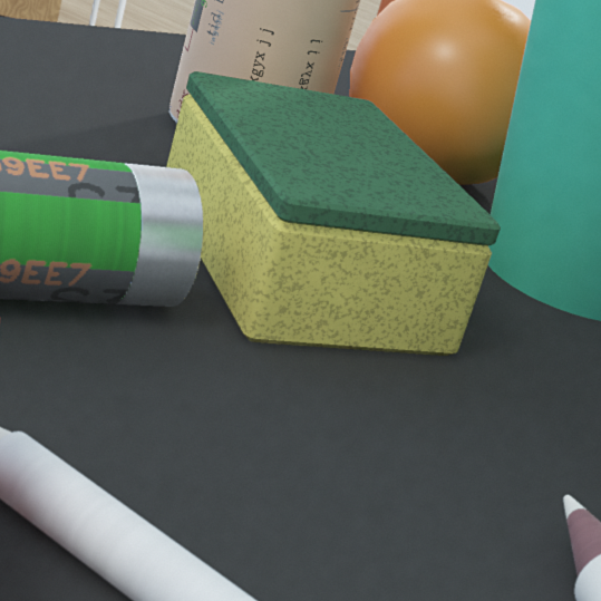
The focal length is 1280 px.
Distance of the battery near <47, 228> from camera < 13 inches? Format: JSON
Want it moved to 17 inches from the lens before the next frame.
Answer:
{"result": true}
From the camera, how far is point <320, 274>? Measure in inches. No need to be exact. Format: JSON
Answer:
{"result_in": 12}
